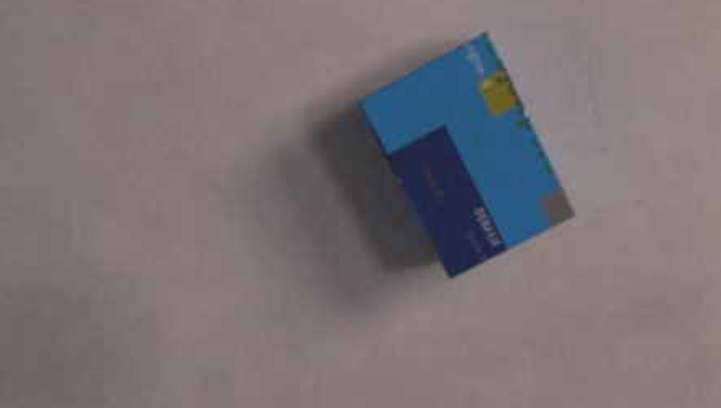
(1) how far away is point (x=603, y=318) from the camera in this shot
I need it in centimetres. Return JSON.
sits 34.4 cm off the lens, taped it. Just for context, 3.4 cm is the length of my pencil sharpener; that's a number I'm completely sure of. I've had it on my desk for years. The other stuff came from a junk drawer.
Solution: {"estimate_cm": 34.4}
